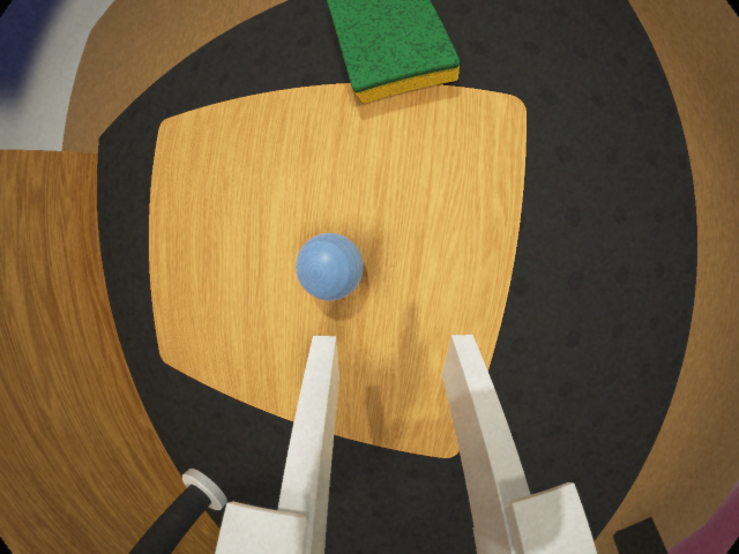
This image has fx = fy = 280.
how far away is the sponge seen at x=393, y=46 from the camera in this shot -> 14 cm.
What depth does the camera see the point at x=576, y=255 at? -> 16 cm.
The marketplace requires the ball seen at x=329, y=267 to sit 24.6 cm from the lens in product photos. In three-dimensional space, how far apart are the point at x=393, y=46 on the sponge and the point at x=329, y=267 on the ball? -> 15.1 cm.
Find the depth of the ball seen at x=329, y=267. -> 15.9 cm.
